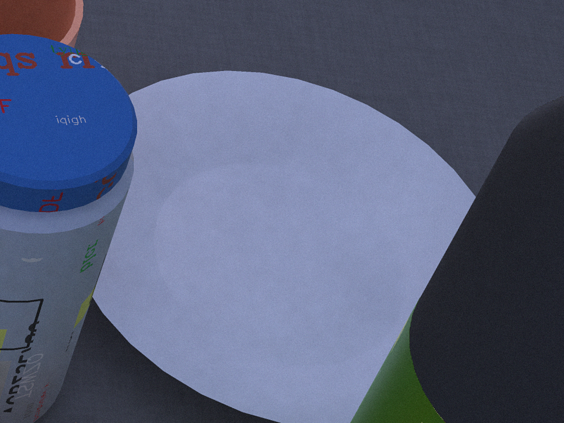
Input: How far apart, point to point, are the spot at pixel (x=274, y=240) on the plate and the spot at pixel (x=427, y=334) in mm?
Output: 243
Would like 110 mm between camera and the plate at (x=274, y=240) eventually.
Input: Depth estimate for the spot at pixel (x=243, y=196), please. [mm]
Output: 771
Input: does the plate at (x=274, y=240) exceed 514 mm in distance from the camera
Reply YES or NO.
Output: YES
